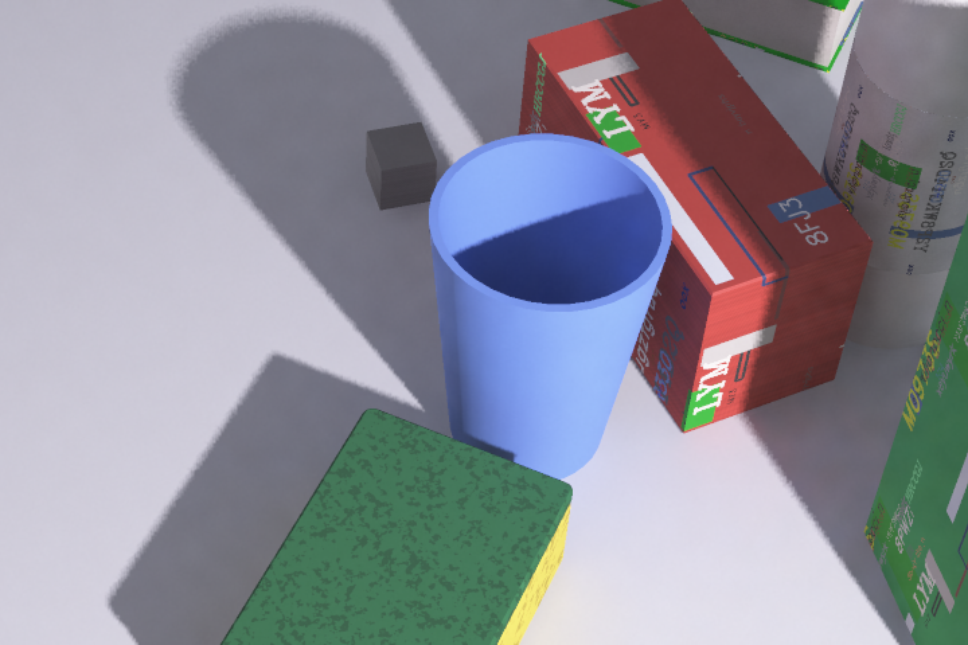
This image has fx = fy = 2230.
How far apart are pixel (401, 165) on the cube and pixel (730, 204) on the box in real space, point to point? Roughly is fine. 5in
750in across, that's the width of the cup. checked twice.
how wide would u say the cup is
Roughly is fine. Roughly 3in. The 750in figure must have the wrong number or unit.
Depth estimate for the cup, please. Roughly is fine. 29in
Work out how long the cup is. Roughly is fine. 4in
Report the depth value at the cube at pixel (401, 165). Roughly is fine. 32in
